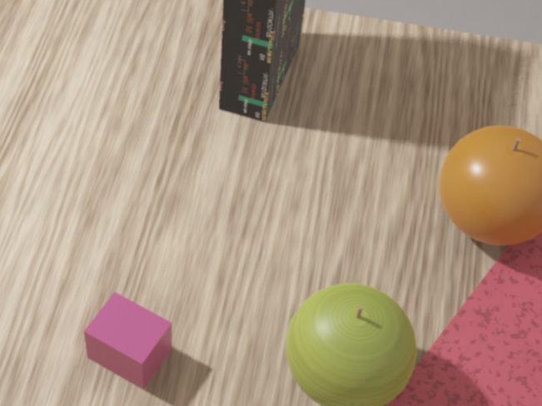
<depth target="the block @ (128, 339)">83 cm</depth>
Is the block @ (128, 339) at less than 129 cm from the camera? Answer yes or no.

yes

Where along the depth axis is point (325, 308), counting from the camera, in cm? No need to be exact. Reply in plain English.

Point (325, 308) is at a depth of 81 cm.

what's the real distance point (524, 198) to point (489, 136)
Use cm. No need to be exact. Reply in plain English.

Between point (524, 198) and point (489, 136), the distance is 6 cm.

